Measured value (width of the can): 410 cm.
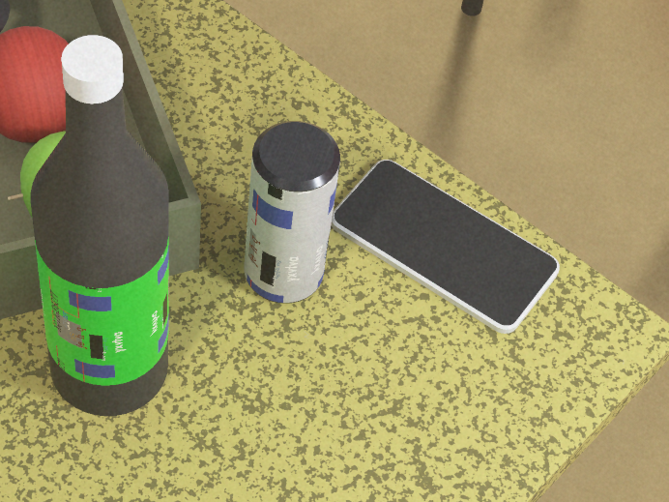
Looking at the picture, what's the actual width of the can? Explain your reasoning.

410 cm can't be right, so I'll go by the picture.
Distance ≈ 100.0 cm
Opposite edges: (249, 208), (332, 215)
Apparent size = √((332 − 249)² + (215 − 208)²) = 83 px
Focal length ≈ 1630 px
Physical size = distance × apparent size ÷ focal length = 100.0 × 83 ÷ 1630 = 5.1 cm
